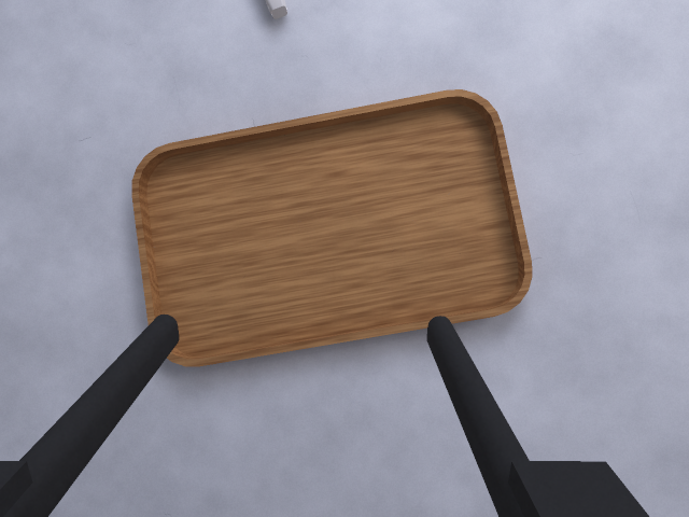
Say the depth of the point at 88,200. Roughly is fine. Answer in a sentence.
The z-distance from the camera to the point at 88,200 is 0.28 m.
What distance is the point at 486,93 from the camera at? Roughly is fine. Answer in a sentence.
Seen from the camera, the point at 486,93 lies at a depth of 0.27 m.
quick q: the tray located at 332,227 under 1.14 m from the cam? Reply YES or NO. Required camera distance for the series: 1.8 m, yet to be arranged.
YES
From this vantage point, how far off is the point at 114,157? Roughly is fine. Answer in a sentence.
Along the camera's viewing axis, the point at 114,157 is 0.28 m out.
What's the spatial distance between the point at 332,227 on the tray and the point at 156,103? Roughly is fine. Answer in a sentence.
The 3D distance between the point at 332,227 on the tray and the point at 156,103 comes to 0.15 m.
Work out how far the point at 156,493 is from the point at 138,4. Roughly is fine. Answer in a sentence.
The direct distance between the point at 156,493 and the point at 138,4 works out to 0.33 m.
